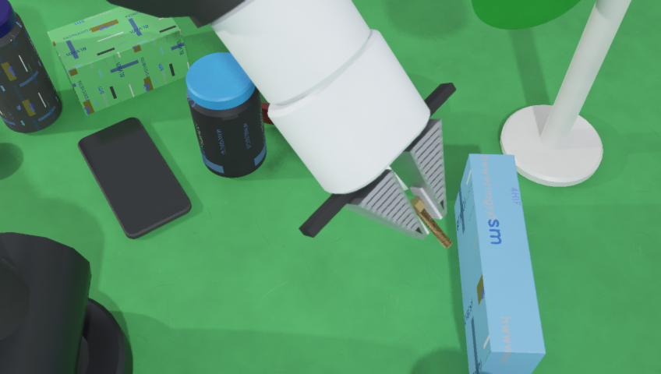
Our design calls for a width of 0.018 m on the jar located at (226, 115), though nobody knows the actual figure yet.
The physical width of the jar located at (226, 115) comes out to 0.067 m.
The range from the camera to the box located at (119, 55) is 0.706 m.
